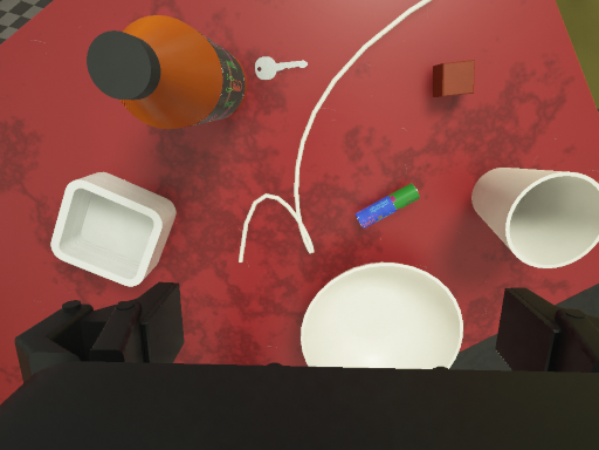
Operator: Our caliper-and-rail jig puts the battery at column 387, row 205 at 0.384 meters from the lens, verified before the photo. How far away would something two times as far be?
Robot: 0.768 meters.
